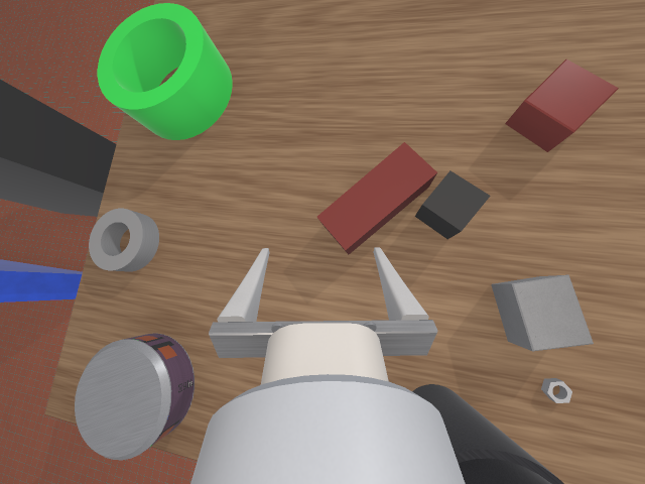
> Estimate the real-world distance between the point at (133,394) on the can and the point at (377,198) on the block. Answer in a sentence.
My estimate is 9.2 inches.
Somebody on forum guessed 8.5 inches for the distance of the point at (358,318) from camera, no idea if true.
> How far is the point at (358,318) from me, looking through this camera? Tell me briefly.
Roughly 8 inches from the viewpoint.
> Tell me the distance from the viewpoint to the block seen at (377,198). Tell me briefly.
7.4 inches or so.
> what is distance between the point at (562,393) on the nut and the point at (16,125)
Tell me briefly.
approx 40.8 inches
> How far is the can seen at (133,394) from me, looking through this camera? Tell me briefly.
7.5 inches.
